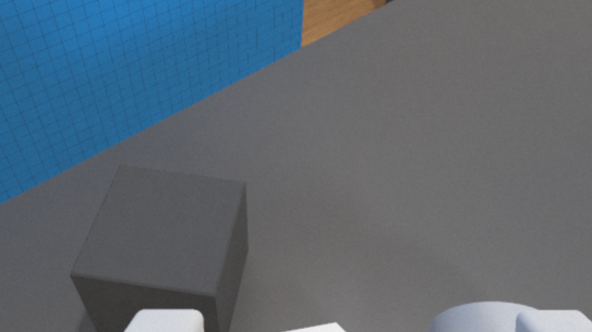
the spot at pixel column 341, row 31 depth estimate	10 inches
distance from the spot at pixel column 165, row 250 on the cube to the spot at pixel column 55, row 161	23 inches
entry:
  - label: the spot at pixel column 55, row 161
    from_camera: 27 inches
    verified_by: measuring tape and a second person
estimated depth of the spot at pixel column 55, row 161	27 inches
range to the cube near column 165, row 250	6 inches
